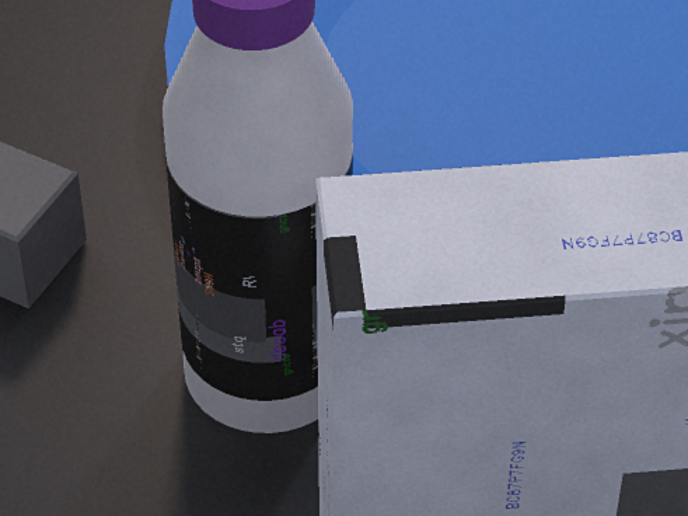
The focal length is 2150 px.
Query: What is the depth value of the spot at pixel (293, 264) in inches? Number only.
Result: 22.2
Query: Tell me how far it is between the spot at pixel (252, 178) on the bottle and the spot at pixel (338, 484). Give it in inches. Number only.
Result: 4
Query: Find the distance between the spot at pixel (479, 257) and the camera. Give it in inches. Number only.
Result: 17
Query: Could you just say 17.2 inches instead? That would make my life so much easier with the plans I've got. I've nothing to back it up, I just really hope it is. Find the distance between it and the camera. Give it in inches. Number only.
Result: 17
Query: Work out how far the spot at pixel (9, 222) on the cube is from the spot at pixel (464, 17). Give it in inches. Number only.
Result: 7.3
